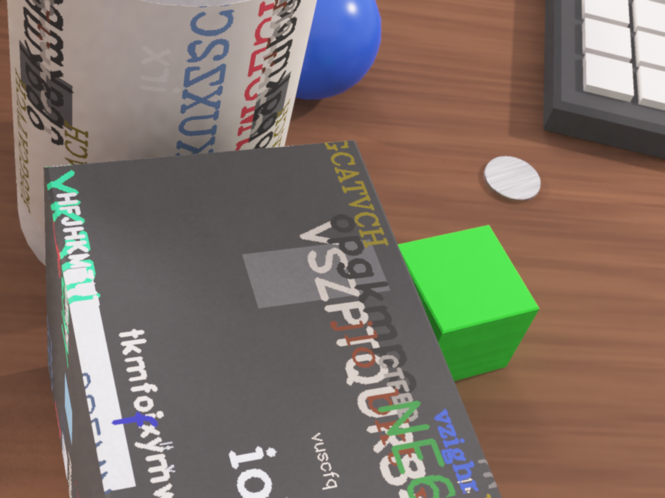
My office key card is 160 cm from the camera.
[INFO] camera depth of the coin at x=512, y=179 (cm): 35
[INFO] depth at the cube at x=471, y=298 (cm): 28
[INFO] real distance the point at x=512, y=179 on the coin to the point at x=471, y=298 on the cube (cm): 8
